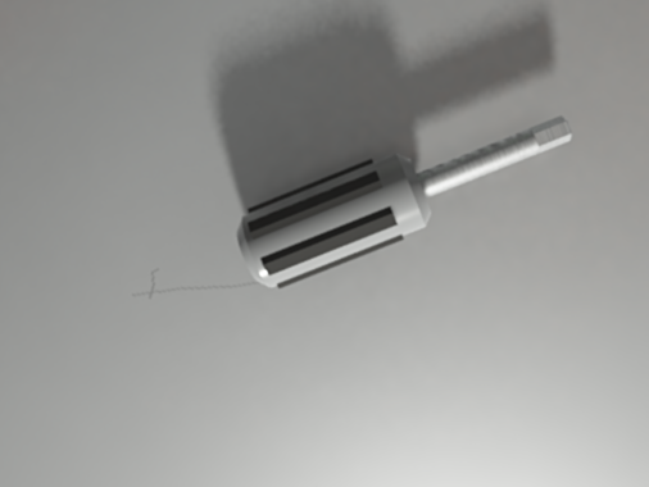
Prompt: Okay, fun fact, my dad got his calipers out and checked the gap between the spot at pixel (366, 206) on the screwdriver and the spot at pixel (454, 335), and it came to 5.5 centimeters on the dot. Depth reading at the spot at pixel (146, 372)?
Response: About 24.6 centimeters.

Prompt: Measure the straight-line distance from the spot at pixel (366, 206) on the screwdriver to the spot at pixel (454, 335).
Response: 5.5 centimeters.

